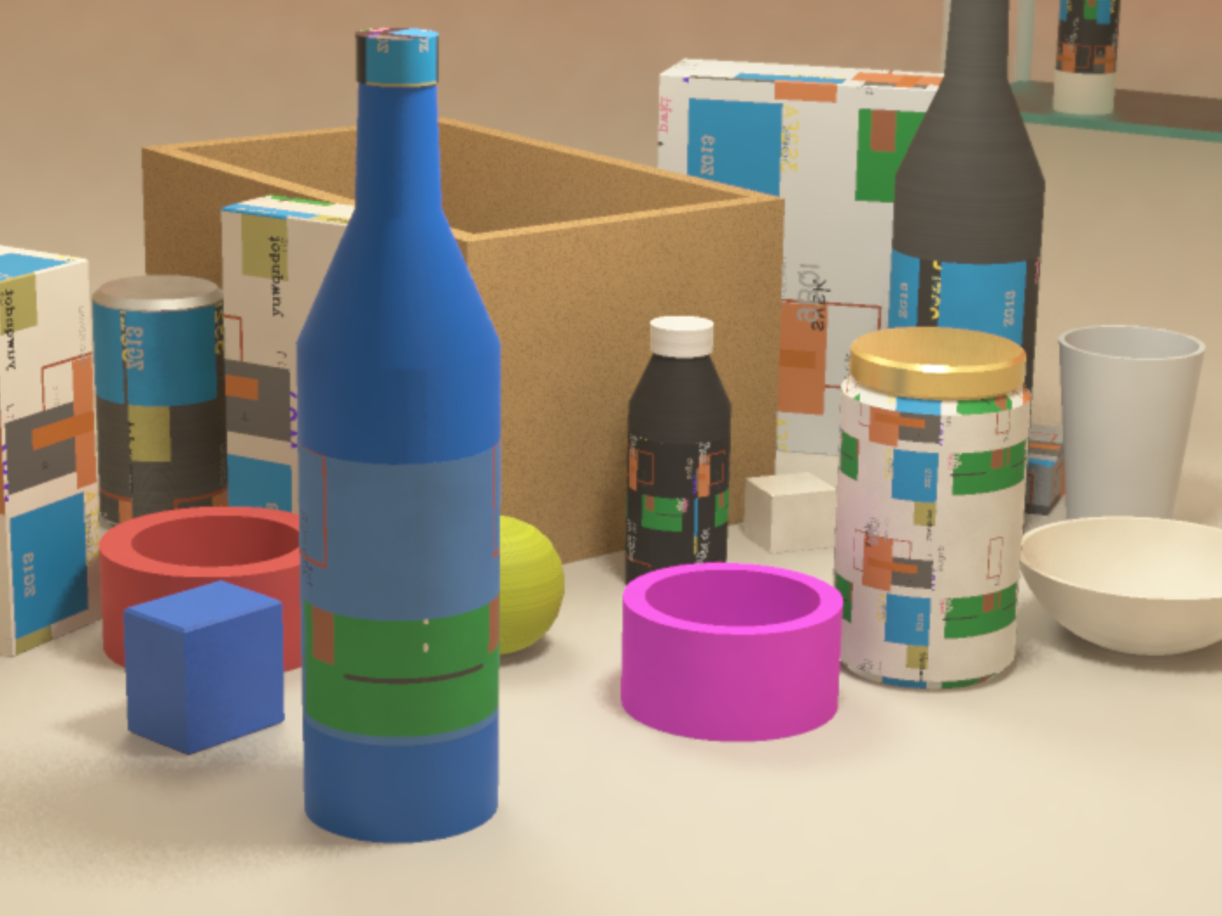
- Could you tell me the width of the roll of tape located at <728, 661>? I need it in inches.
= 3.6
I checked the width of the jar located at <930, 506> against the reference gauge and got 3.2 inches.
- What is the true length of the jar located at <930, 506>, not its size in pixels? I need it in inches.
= 6.3
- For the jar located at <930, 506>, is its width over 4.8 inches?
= nope
